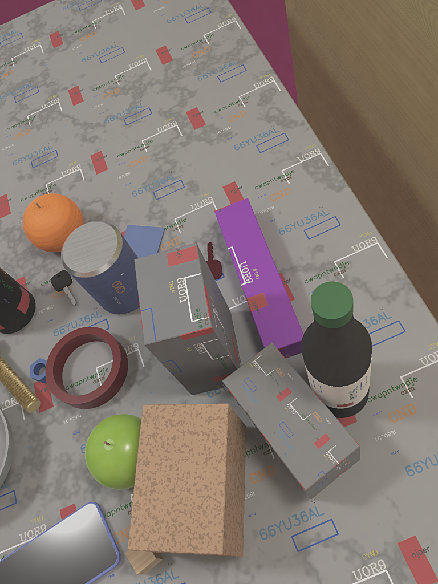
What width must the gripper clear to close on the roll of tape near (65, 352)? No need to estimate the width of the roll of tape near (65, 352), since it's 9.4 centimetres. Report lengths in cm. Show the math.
Physical size ~ 9.4 cm (as stated)
No estimate is needed, so the answer is 9.4 cm.
